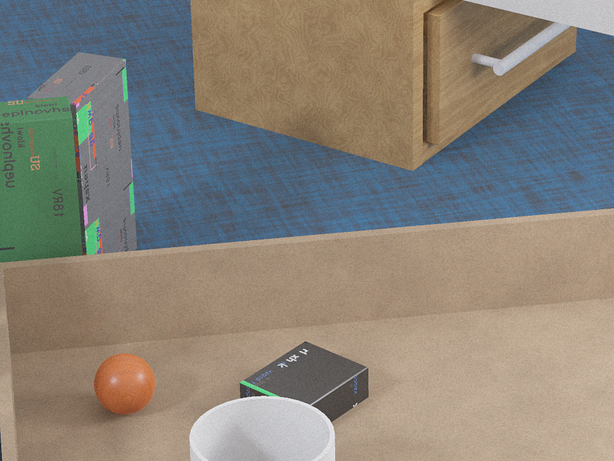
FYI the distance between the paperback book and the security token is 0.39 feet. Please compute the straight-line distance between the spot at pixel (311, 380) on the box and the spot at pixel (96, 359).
Approx. 0.6 feet

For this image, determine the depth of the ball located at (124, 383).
Approx. 5.3 feet

